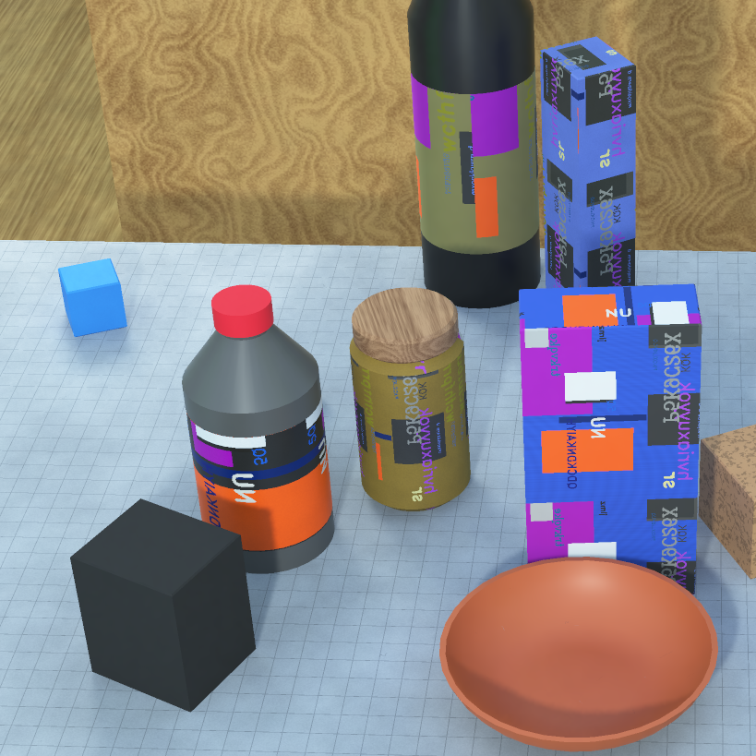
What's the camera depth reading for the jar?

1075 millimetres

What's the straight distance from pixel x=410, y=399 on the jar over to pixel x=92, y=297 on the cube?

291 millimetres

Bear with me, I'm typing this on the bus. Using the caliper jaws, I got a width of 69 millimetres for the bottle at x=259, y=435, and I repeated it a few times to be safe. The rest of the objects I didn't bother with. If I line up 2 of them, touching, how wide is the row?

138 millimetres

